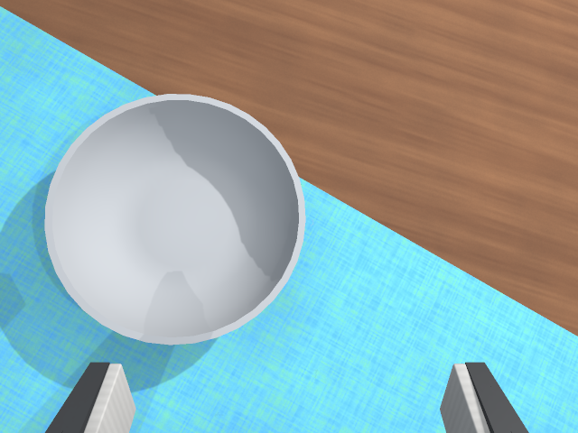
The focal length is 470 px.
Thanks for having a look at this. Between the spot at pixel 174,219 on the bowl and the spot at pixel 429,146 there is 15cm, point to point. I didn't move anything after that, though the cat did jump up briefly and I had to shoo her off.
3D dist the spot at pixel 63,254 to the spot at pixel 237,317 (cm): 8
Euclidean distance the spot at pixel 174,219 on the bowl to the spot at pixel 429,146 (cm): 15
